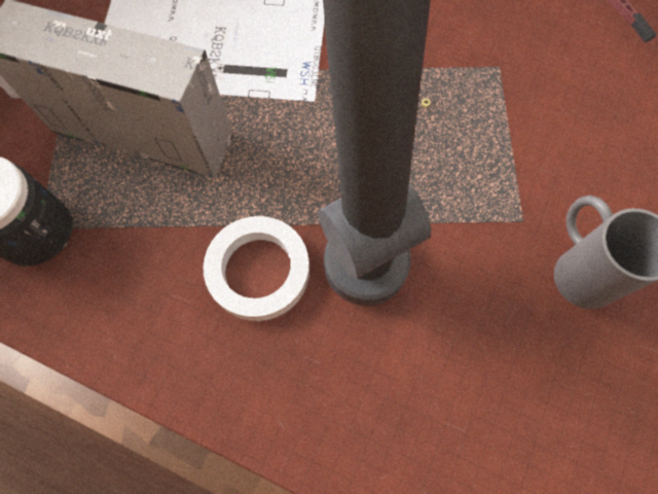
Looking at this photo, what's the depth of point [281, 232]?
22.6 in.

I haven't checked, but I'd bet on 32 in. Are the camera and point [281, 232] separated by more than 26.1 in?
Nope.

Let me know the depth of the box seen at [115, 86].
19.4 in.

